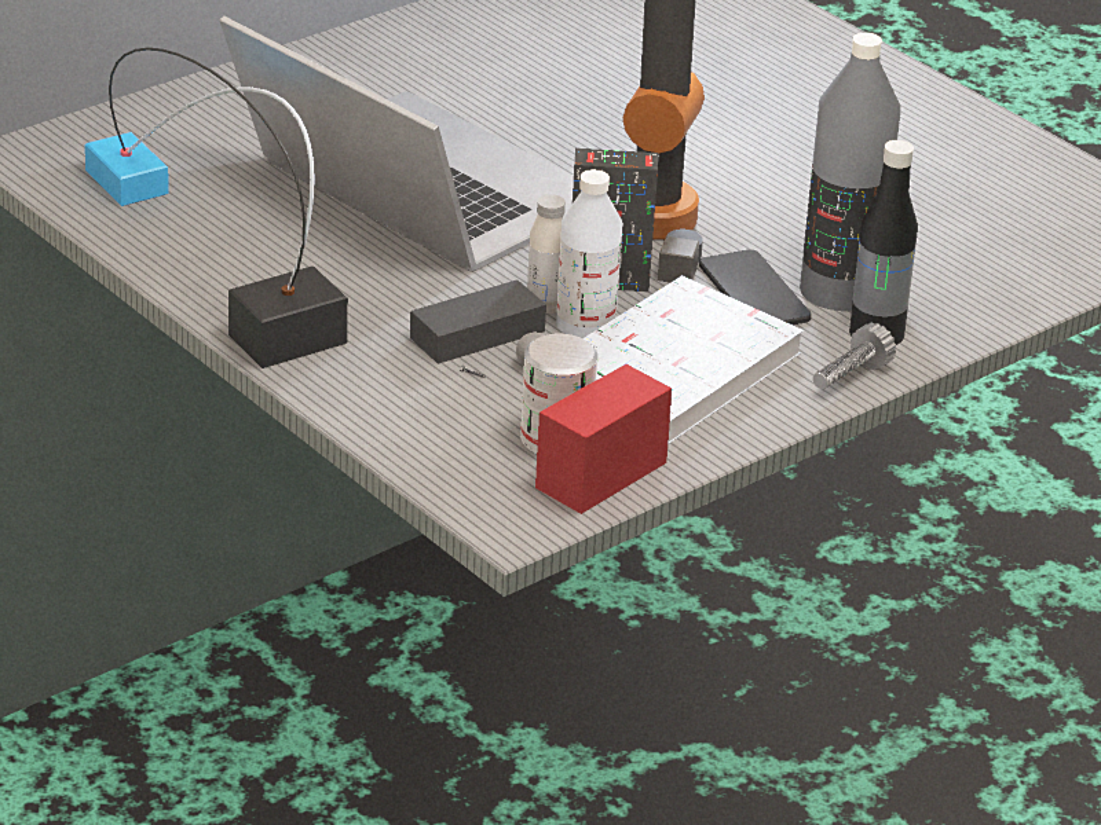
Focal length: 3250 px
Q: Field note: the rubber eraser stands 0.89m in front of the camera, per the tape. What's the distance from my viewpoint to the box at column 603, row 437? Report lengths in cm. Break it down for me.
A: Actual size ≈ 15.5 cm
Edges: (536, 476), (670, 401)
Apparent size = √((670 − 536)² + (476 − 401)²) = 154 px
Depth = focal length × actual size ÷ apparent size = 3250 × 15.5 ÷ 154 = 327.1 cm
